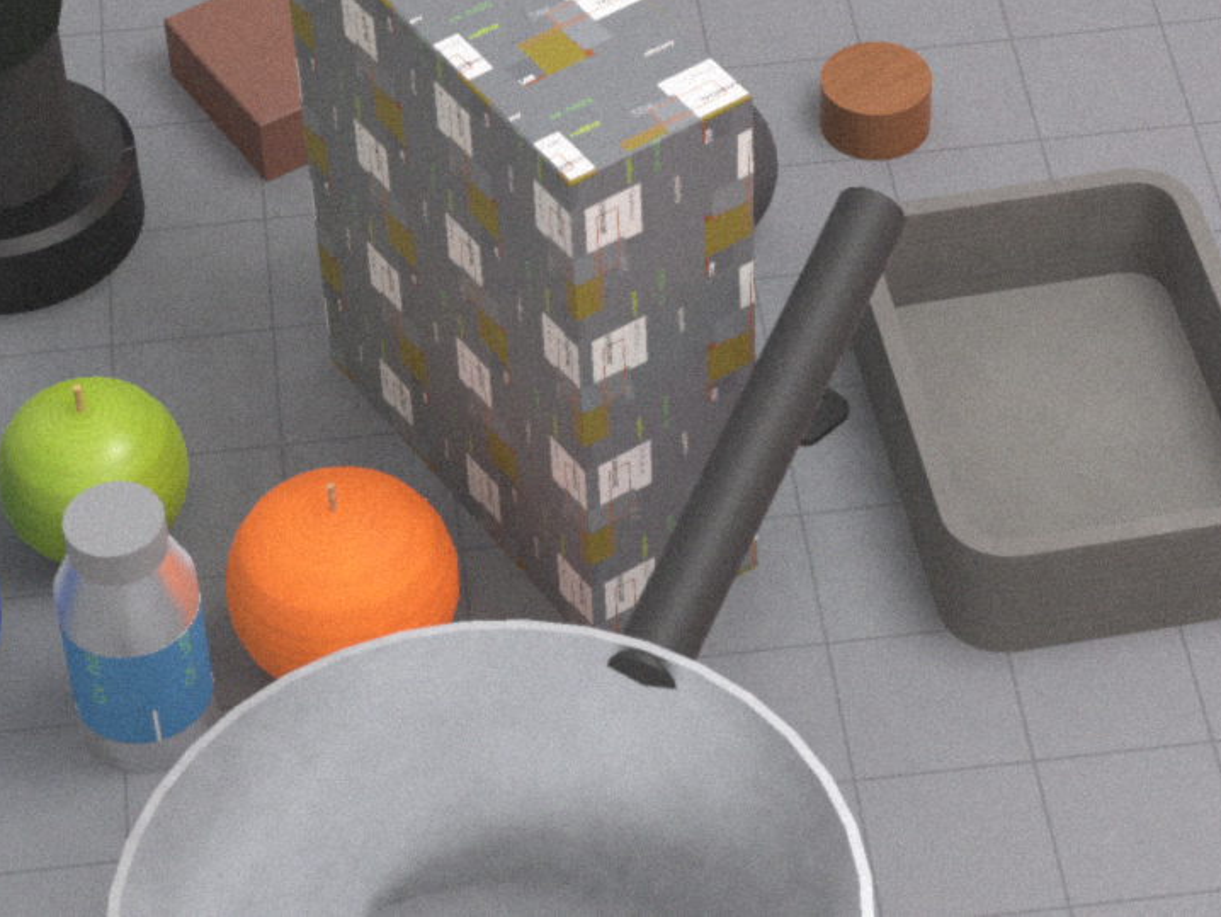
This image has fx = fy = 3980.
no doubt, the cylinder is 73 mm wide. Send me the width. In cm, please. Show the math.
Physical size ≈ 7.3 cm (given)
No estimate is needed, so the answer is 7.3 cm.
